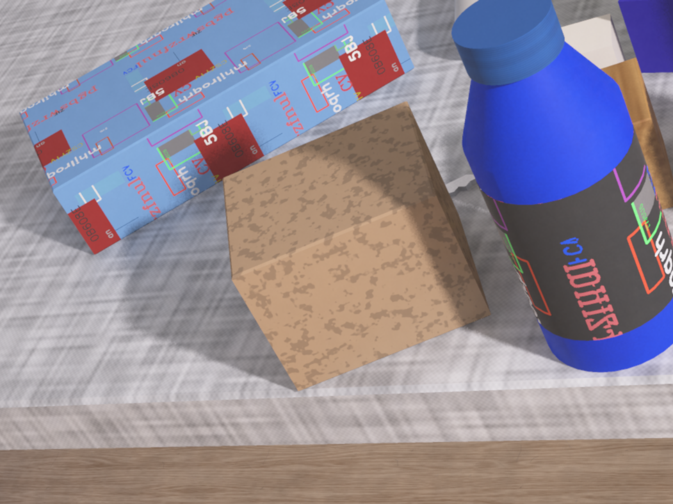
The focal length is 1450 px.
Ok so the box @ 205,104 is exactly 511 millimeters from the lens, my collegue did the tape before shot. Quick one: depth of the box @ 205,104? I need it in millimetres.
511 millimeters.
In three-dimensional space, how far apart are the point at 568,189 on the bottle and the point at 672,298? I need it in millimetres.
About 51 millimeters.
